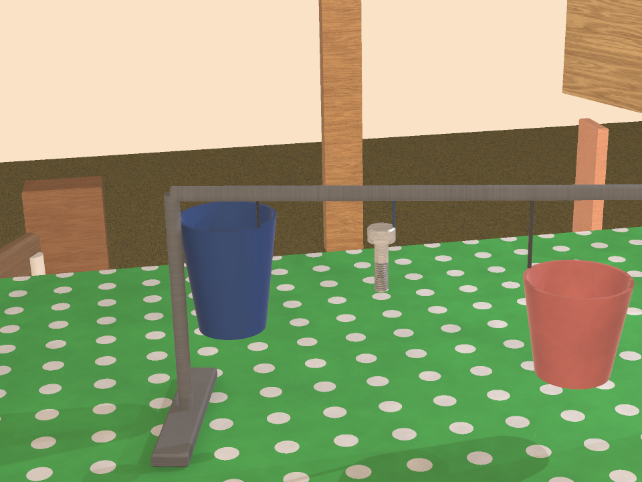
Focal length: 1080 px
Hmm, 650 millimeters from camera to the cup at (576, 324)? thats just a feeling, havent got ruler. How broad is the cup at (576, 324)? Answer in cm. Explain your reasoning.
Distance from the camera: about 84.7 cm
Edges: (529, 324), (623, 324)
Size in the image = 623 - 529 = 94 px
True size = distance from the camera * size in the image / focal length = 84.7 * 94 / 1080 = 7.4 cm
